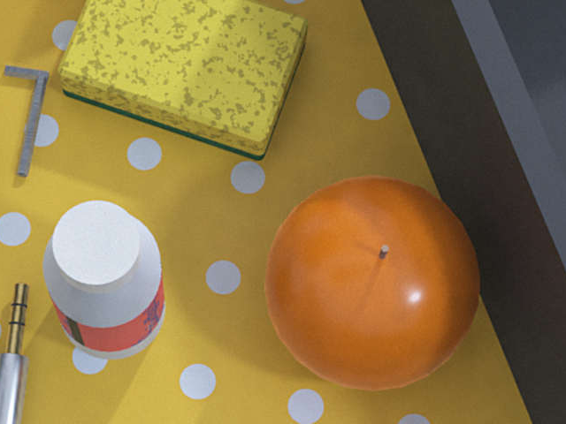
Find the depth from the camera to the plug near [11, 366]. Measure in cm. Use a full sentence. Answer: The distance from the camera to the plug near [11, 366] is 61.3 centimeters.
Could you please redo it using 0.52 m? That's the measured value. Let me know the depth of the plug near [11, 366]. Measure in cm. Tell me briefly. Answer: The camera depth at the plug near [11, 366] is 52 centimeters.
